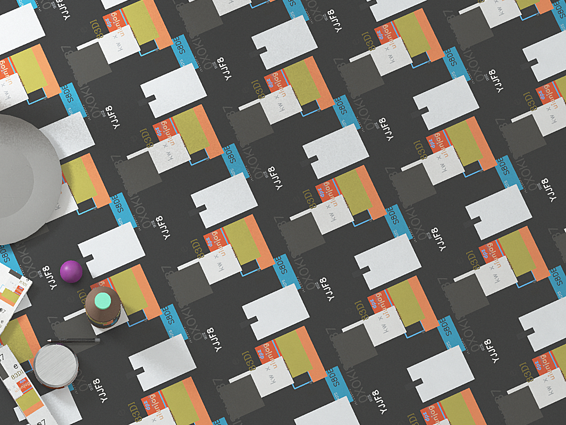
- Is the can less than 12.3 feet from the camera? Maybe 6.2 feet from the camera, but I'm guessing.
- Nope
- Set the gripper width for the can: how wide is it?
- Approximately 0.3 feet.
